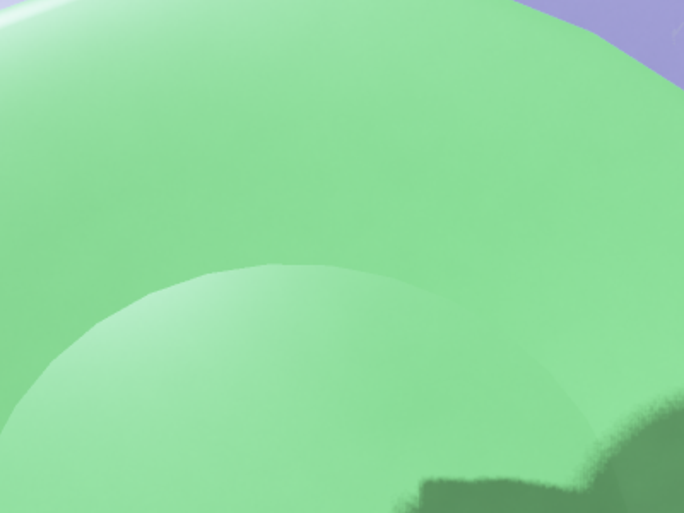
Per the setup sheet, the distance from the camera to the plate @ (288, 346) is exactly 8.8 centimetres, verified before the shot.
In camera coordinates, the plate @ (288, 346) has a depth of 8.8 centimetres.
